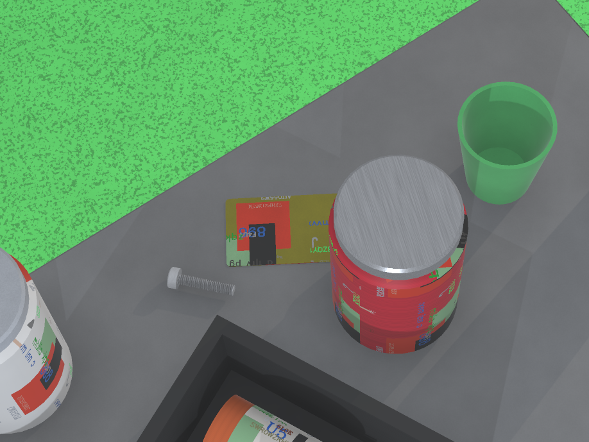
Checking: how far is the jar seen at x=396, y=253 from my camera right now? 917 millimetres
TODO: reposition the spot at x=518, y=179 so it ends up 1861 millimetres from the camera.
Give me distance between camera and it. 1036 millimetres
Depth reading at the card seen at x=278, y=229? 1086 millimetres
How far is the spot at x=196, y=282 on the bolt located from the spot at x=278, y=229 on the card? 73 millimetres
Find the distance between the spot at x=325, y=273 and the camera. 1071 millimetres
